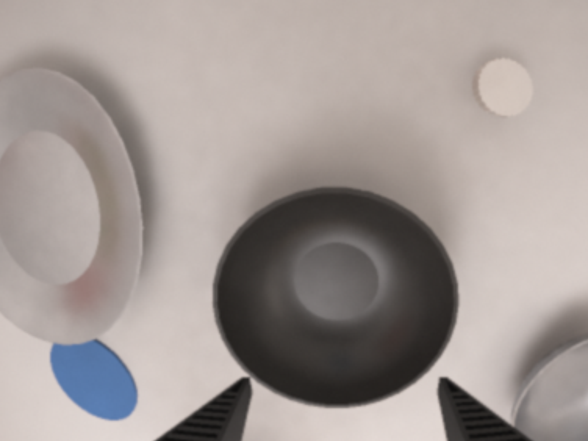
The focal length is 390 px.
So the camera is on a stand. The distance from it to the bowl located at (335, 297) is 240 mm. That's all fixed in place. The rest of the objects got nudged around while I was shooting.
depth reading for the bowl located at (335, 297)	240 mm
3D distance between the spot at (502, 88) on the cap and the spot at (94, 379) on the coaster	366 mm
